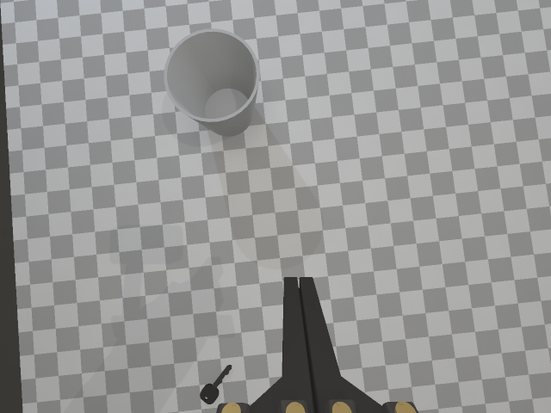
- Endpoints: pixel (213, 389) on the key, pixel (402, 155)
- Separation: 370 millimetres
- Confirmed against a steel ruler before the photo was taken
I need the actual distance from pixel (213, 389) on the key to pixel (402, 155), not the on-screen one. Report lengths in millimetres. 370
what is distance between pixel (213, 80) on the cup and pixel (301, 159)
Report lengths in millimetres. 142
